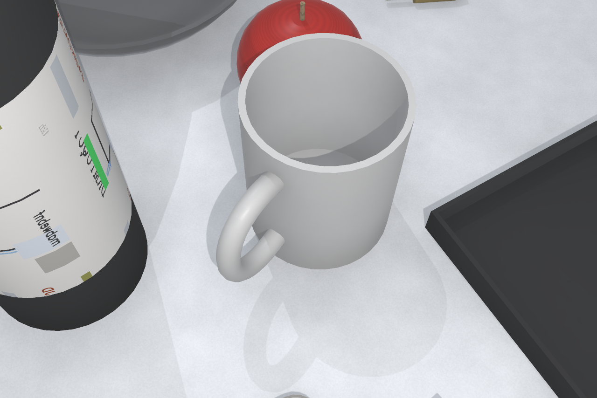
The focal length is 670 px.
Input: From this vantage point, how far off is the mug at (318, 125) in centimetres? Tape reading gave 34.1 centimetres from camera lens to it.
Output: 34.1 centimetres
